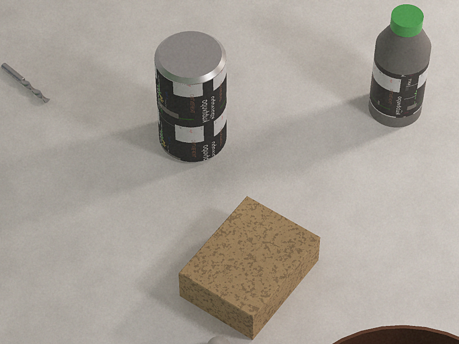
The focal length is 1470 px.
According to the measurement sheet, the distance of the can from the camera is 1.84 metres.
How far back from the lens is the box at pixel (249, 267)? 1.79 metres
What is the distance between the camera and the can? 1.84 metres
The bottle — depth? 1.89 metres
